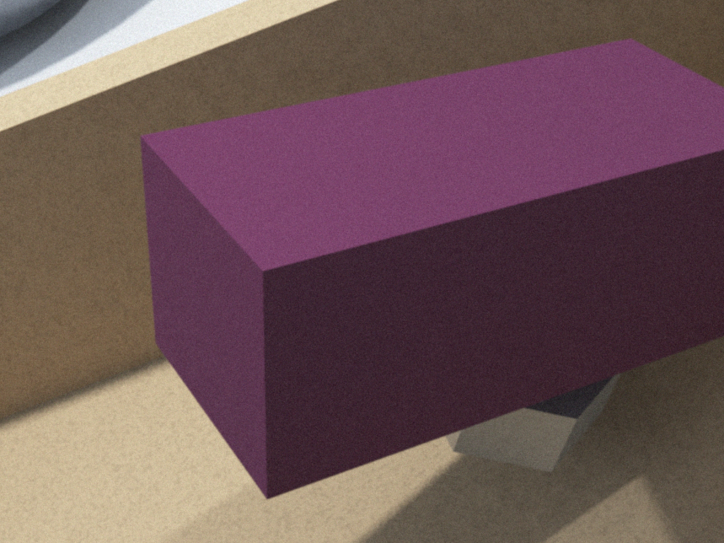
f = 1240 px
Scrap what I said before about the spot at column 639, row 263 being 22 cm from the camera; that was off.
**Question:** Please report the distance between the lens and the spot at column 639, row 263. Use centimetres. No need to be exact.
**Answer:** The camera is separated from the spot at column 639, row 263 by 20 cm.

